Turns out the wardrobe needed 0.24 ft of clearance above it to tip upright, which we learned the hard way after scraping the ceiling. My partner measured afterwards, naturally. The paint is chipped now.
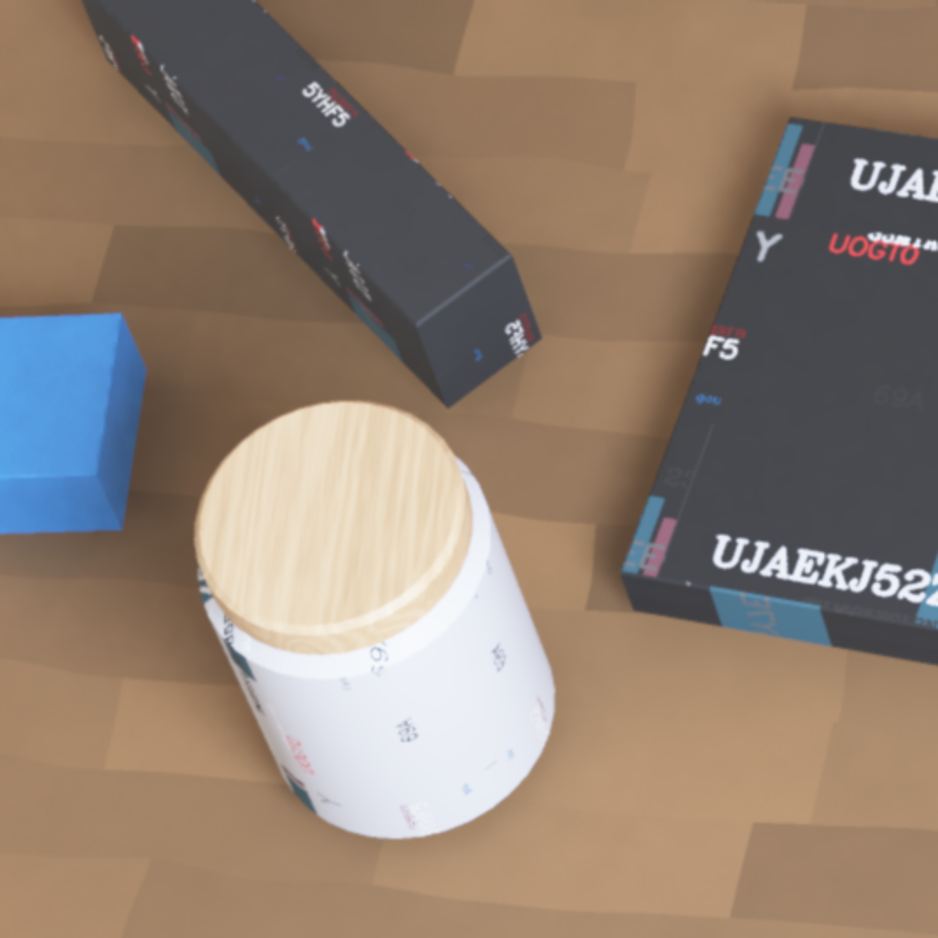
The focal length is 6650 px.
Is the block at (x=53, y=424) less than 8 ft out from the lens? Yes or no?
yes
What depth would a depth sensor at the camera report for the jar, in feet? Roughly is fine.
6
